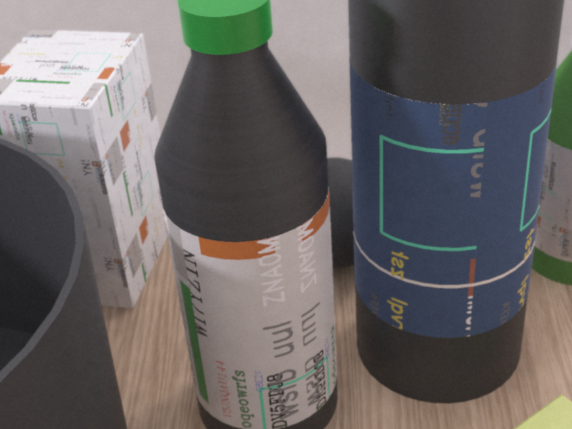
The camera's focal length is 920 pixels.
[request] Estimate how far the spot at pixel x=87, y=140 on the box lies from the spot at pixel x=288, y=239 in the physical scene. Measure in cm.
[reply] 13
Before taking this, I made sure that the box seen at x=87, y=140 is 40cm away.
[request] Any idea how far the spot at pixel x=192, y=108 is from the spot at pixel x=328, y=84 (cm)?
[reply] 42
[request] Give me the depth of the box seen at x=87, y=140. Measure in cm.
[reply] 40
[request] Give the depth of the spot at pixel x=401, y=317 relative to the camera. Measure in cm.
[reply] 38
